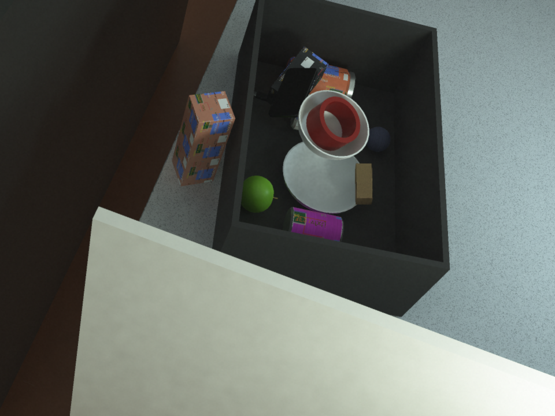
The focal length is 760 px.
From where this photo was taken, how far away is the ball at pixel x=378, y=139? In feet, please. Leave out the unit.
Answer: 5.6
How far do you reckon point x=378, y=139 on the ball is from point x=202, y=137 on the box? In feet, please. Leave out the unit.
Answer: 1.5
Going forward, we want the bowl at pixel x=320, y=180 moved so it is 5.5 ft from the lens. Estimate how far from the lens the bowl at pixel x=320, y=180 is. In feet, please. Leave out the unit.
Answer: 5.4
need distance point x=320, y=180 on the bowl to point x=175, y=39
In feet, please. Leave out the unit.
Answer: 4.6
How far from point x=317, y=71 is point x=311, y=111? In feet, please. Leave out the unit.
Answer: 0.5
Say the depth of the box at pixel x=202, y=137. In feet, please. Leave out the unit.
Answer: 4.7
